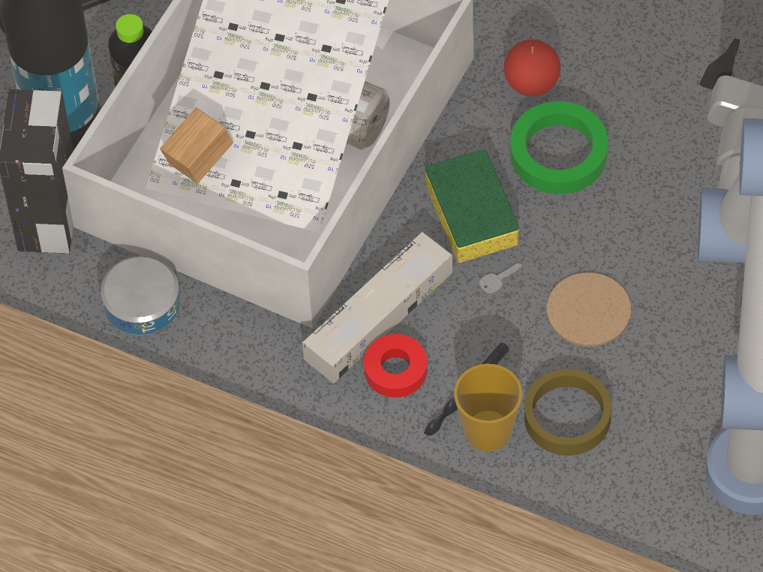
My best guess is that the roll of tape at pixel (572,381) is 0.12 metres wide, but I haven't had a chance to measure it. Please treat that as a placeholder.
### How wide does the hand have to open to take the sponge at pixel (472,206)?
It's about 0.08 metres across.

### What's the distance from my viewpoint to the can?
The depth is 3.66 metres.

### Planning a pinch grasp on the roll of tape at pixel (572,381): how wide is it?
0.09 metres

